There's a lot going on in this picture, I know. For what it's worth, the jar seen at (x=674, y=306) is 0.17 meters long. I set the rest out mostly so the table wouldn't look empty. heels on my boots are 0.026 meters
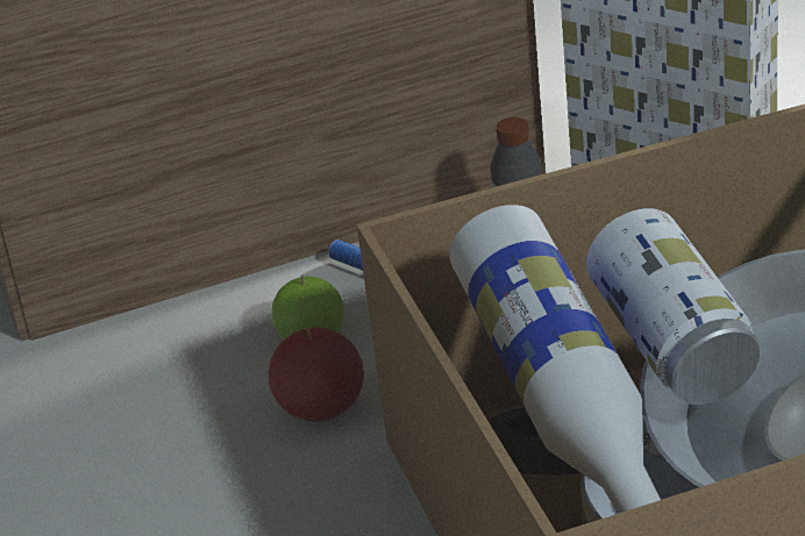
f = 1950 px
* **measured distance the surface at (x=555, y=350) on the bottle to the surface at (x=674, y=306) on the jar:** 0.1 meters.
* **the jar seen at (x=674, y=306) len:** 0.17 meters.
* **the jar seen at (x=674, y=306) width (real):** 0.08 meters.
